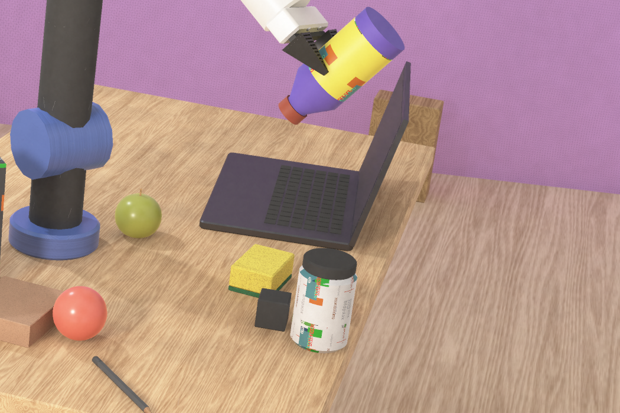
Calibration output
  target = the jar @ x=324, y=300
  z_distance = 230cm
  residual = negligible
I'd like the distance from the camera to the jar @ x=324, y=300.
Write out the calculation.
Distance = 230.0 cm (your figure)
So the depth is 230.0 cm.
